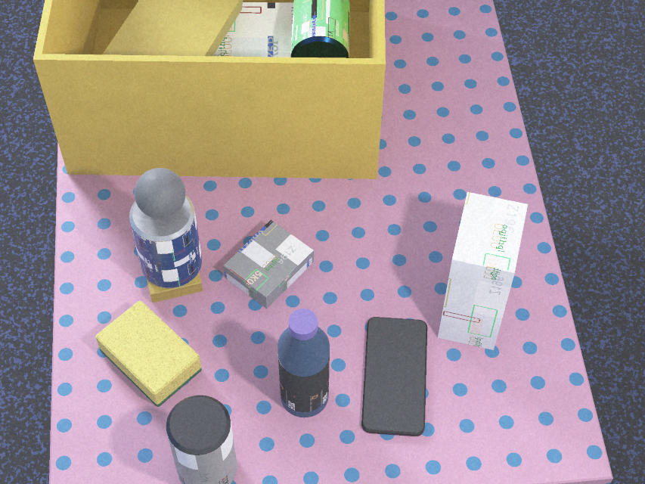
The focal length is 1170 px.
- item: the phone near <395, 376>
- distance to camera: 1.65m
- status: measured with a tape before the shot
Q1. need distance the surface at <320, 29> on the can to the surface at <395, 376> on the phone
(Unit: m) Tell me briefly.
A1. 0.54m

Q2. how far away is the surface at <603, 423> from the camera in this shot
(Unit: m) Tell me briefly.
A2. The depth is 2.83m.

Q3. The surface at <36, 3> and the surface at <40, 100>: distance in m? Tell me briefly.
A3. I get 0.39m.

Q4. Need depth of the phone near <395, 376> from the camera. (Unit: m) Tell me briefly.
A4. The camera is 1.65m from the phone near <395, 376>.

